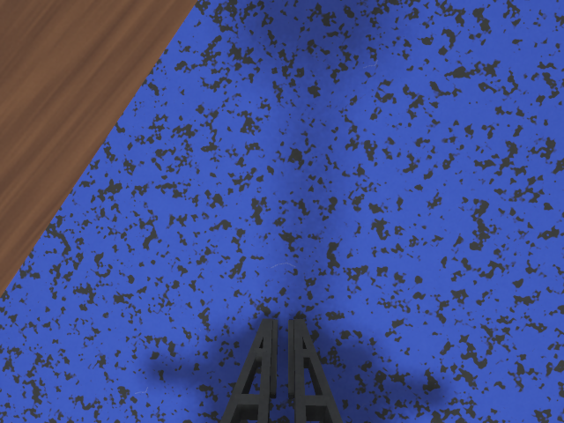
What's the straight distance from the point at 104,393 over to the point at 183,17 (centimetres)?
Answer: 16.8
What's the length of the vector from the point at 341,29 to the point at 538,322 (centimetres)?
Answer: 14.1
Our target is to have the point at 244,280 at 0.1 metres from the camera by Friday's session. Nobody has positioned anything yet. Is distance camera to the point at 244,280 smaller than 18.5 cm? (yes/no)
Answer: Yes.
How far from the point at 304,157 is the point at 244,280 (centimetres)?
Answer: 5.8
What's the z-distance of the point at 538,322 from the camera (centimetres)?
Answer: 13.1
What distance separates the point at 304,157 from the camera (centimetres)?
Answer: 13.9
